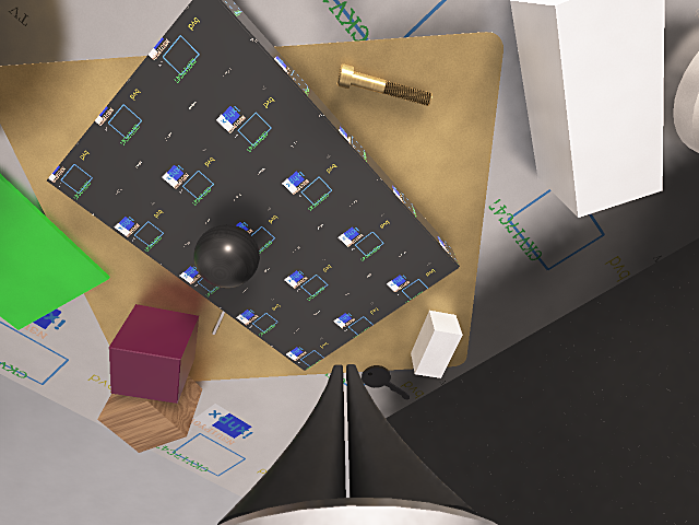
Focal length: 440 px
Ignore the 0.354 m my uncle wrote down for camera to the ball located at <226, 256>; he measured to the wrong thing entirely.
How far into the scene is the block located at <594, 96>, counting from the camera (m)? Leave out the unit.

0.21

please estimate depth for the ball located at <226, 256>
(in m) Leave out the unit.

0.254

